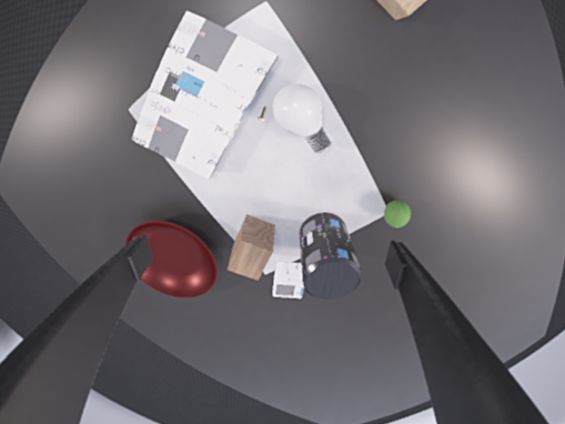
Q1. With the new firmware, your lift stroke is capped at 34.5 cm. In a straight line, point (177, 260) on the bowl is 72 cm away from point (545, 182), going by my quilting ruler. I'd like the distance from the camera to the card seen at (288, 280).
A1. 47 cm

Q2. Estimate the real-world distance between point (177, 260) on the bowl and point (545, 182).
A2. 72 cm

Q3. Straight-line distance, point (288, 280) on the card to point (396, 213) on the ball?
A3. 22 cm

